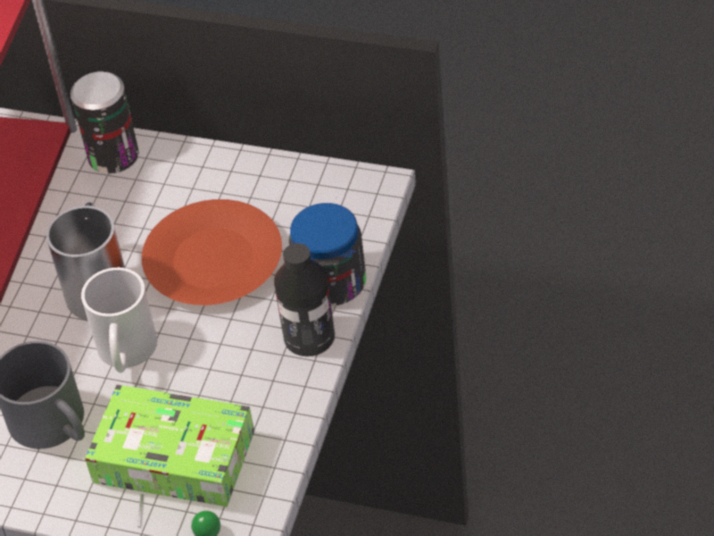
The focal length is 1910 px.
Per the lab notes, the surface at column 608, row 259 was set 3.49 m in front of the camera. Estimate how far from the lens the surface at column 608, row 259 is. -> 3.49 m from the camera.
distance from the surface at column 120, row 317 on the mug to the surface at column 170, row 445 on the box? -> It comes to 0.17 m.
